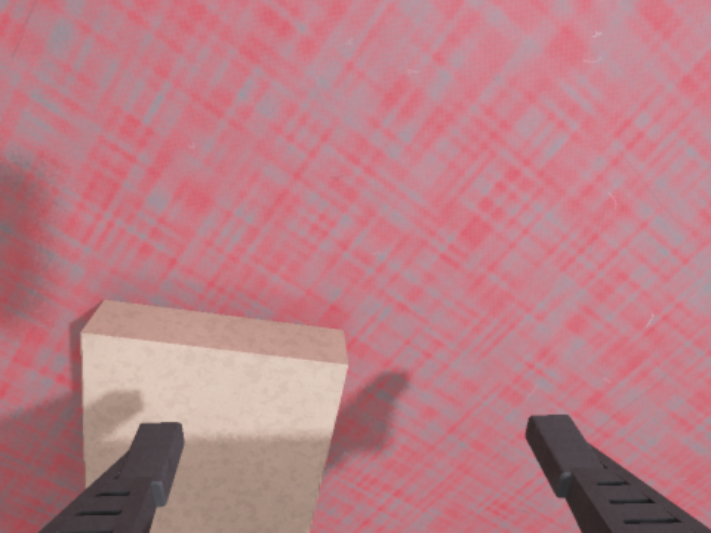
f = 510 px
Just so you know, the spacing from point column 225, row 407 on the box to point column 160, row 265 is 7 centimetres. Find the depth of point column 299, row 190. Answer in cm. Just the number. 21.9
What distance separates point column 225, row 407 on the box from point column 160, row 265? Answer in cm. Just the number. 7
